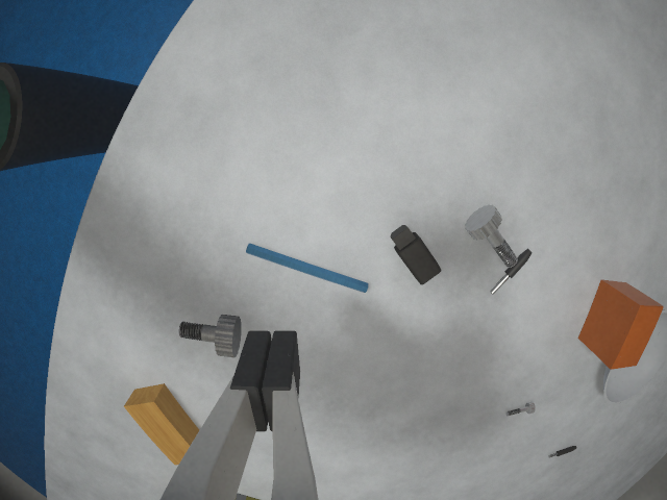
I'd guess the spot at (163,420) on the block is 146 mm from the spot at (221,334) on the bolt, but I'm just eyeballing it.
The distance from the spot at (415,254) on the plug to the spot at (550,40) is 183 mm.
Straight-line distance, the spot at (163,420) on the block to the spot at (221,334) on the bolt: 116 mm.
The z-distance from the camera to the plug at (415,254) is 200 mm.
